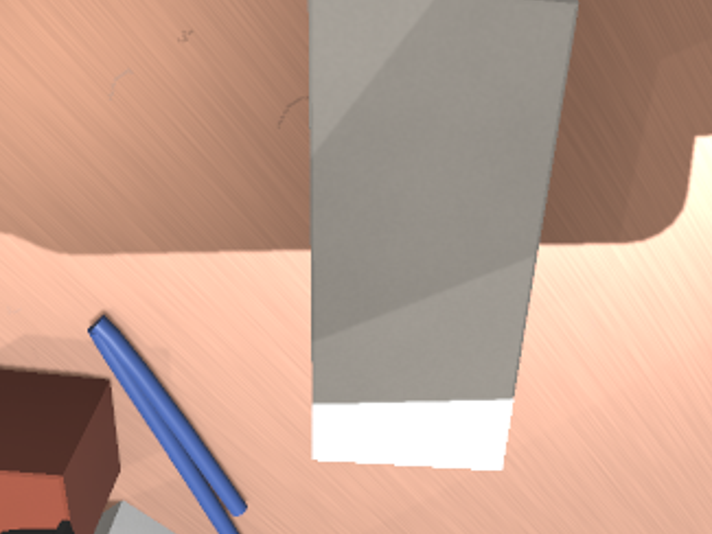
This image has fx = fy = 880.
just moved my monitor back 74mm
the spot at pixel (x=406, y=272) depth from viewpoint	134mm
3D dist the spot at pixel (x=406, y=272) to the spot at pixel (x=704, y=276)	78mm
